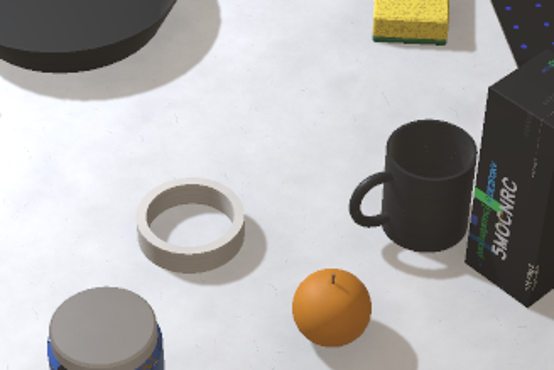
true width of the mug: 0.08 m
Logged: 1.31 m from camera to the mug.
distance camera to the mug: 1.31 m
